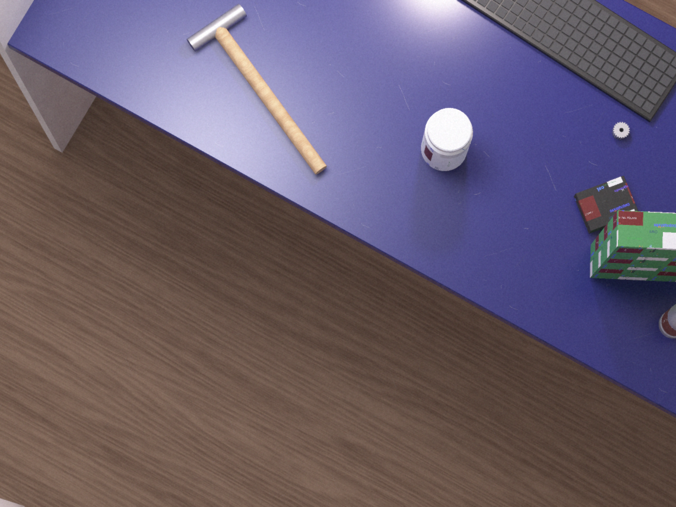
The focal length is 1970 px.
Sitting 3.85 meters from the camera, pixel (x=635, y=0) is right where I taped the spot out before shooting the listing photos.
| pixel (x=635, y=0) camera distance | 3.85 meters |
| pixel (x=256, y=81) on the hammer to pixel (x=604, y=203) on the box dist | 0.57 meters |
